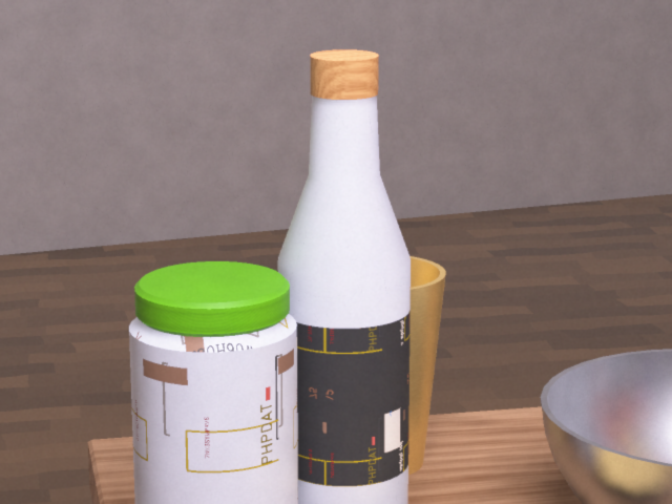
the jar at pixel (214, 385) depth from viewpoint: 30 inches
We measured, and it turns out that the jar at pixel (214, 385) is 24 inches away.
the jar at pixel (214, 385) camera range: 24 inches
